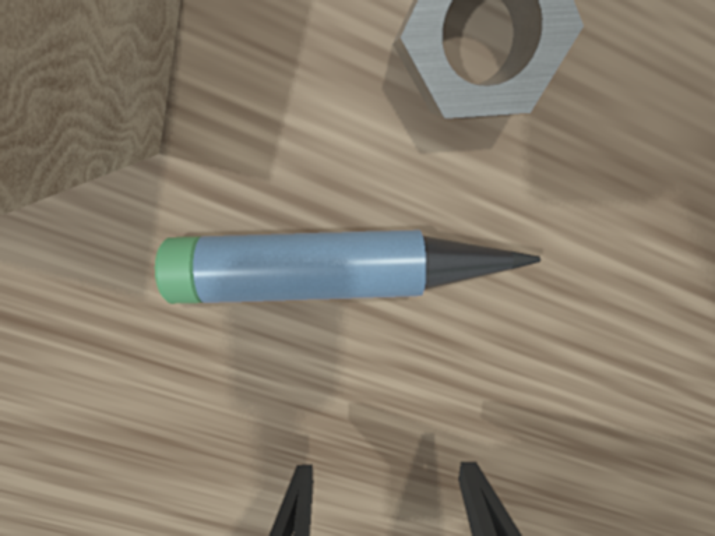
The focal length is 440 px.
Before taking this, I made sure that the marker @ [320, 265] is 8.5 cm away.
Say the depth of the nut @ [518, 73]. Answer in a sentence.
It's 7.3 cm away.
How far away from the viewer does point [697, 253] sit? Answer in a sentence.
The depth is 10.1 cm.
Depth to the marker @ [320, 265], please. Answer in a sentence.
It's 8.5 cm.
